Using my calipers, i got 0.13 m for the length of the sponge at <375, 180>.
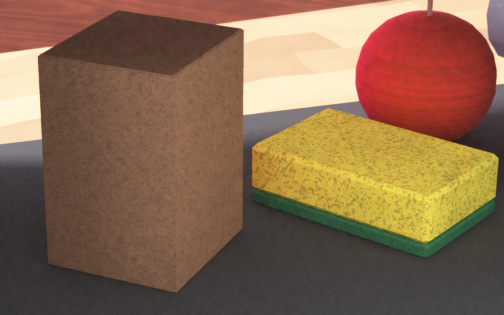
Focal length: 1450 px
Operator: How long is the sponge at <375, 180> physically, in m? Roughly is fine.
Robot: It's 0.13 m.
